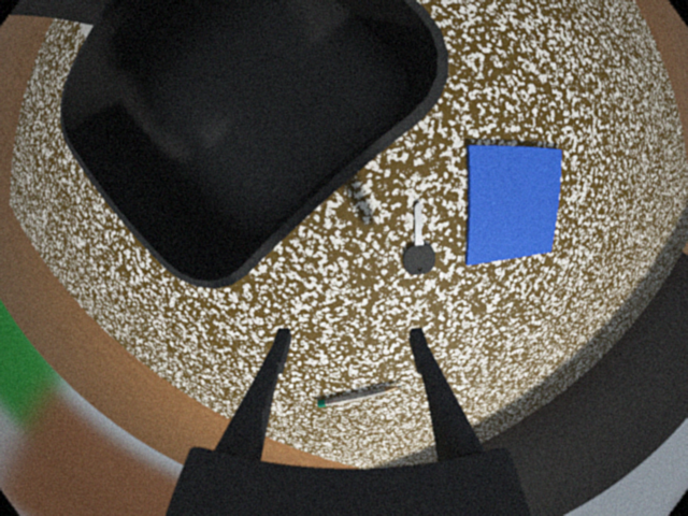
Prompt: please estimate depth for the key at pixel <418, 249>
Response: 7.3 inches

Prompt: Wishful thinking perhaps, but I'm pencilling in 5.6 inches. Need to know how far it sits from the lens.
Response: 7.3 inches

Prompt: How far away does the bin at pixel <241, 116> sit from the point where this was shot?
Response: 5.7 inches

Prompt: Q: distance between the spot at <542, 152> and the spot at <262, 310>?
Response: 10.5 inches

